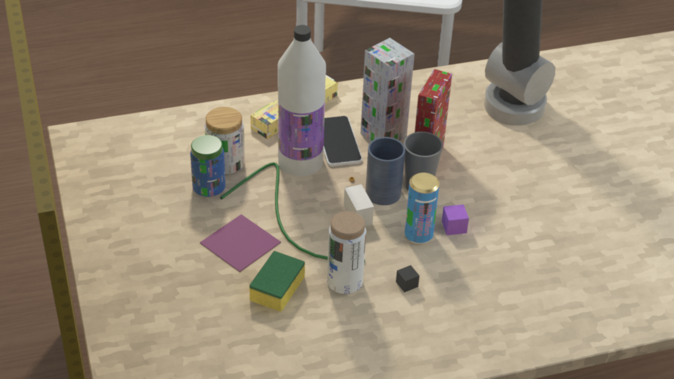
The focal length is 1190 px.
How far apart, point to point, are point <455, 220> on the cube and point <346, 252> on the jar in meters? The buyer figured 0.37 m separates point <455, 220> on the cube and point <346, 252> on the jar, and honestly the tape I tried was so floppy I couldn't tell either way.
Approx. 0.27 m.
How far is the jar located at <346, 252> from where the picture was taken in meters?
Approx. 2 m.
